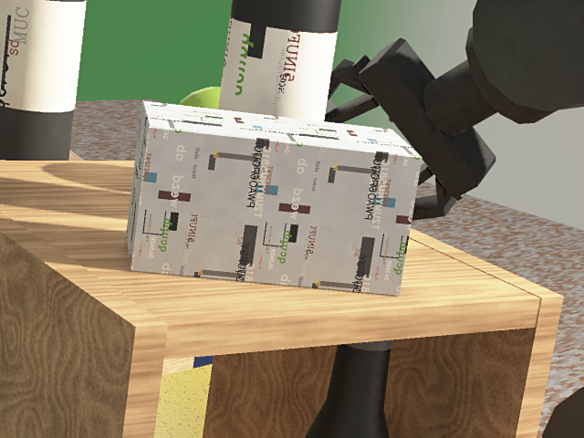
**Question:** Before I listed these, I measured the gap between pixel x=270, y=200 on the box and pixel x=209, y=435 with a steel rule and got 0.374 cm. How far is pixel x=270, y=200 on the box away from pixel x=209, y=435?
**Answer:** That 0.374 cm doesn't fit this picture. I'd estimate 0.374 m.

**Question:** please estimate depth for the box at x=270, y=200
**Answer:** Around 0.703 m.

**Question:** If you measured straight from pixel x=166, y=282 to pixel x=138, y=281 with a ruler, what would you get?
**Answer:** Around 0.014 m.

